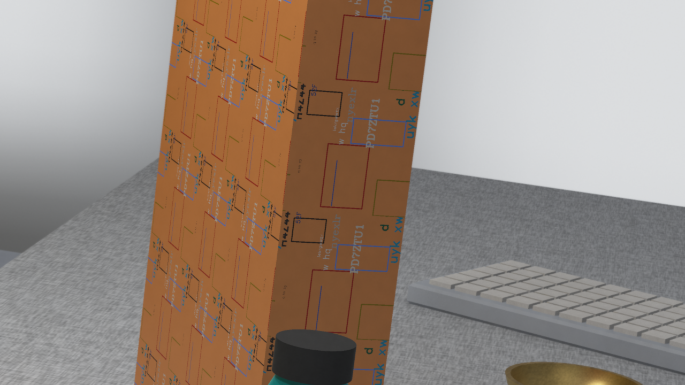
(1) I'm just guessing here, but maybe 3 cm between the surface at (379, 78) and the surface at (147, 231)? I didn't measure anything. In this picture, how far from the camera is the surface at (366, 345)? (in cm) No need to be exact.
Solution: 101
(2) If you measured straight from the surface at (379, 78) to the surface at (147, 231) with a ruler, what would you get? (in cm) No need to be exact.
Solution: 69
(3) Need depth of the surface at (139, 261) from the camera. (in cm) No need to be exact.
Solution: 156
